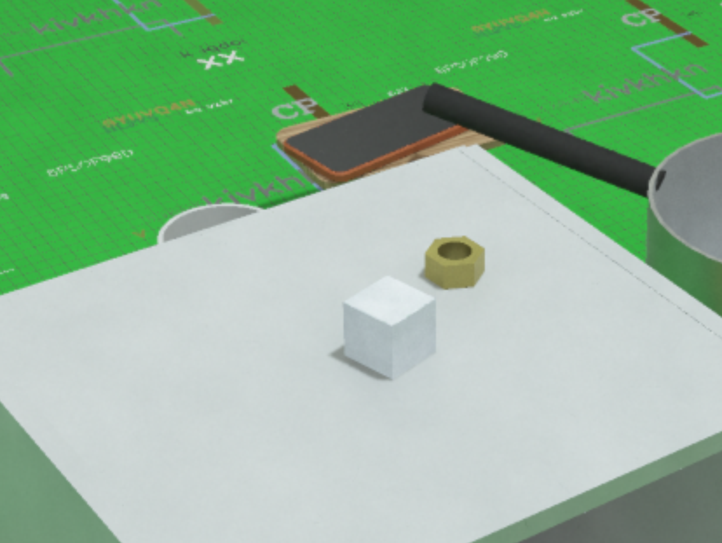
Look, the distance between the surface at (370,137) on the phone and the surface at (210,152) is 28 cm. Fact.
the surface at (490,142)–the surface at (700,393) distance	83.4 cm
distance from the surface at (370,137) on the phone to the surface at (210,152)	28 cm
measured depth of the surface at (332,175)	200.5 cm
